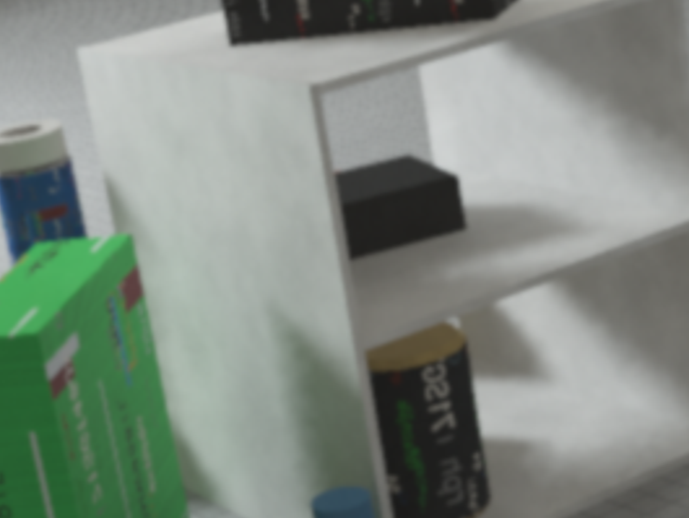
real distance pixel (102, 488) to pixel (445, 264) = 24.6 cm
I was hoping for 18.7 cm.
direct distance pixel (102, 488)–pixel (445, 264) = 24.6 cm
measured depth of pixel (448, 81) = 142.8 cm
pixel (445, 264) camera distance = 123.7 cm
